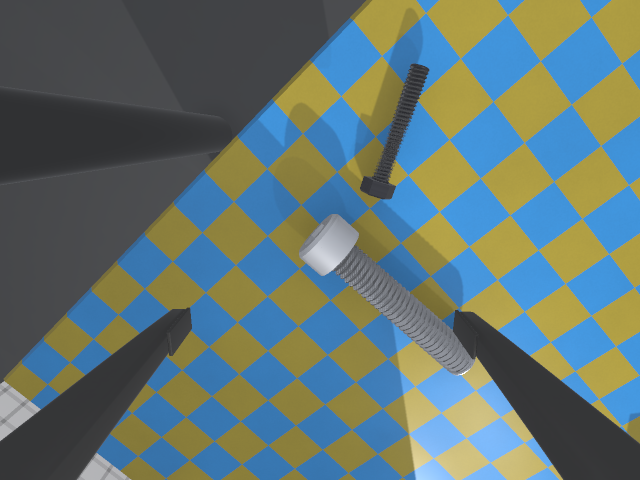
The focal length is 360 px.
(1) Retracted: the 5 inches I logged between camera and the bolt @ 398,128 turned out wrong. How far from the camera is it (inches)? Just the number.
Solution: 6
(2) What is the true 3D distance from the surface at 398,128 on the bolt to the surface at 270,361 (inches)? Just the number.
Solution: 5
